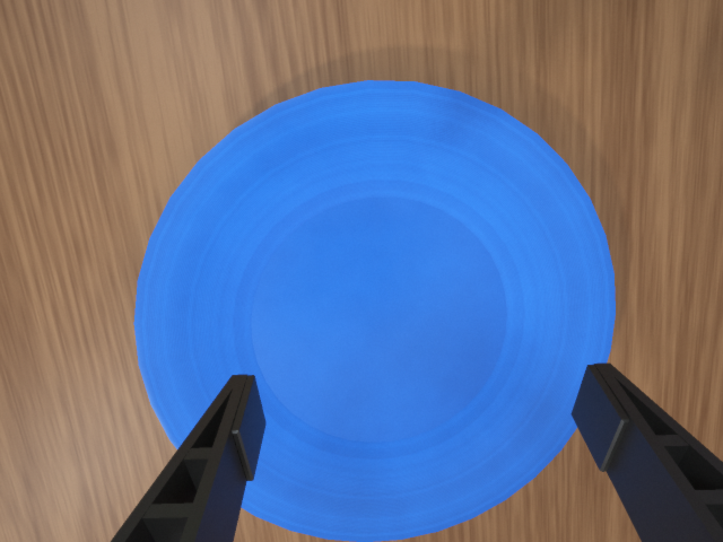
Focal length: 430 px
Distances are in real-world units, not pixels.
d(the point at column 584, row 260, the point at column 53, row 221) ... 9.4 inches
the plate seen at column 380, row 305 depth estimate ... 8.1 inches
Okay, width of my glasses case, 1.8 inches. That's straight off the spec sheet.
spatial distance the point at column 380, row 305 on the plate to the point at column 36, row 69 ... 6.9 inches
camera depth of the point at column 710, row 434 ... 9.6 inches
